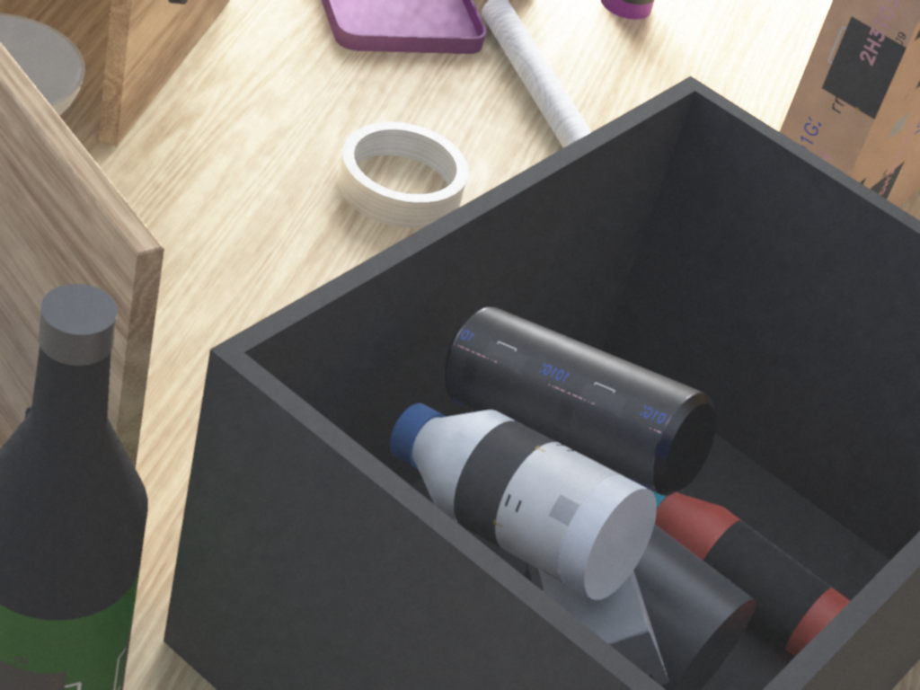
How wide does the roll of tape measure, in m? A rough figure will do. 0.09 meters
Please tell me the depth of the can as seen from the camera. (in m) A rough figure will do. 0.87 meters
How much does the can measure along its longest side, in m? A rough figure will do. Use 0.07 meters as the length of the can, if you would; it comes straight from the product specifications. 0.07 meters
